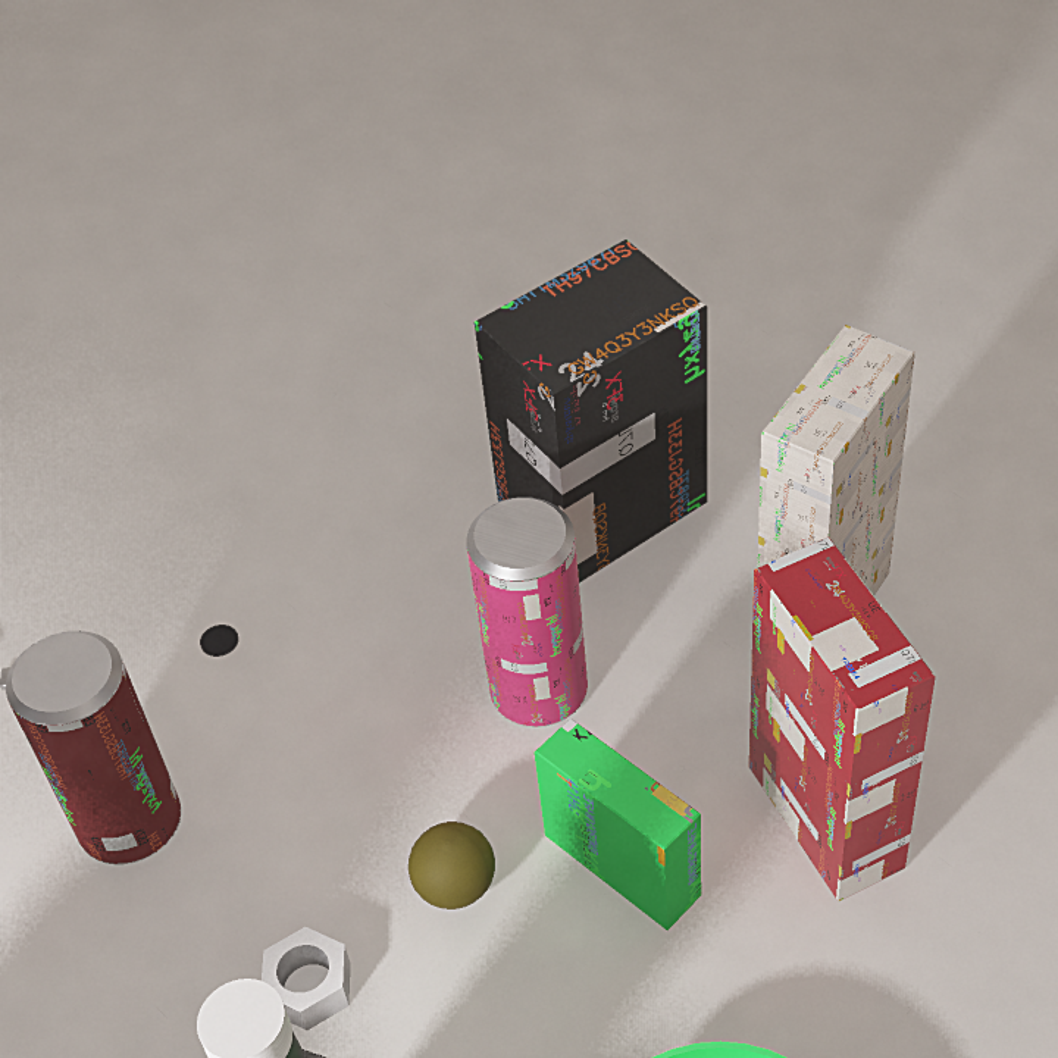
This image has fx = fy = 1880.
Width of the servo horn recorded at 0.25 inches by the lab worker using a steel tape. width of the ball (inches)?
Something like 1.6 inches.
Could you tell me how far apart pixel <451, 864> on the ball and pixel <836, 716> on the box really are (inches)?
approx 8.3 inches
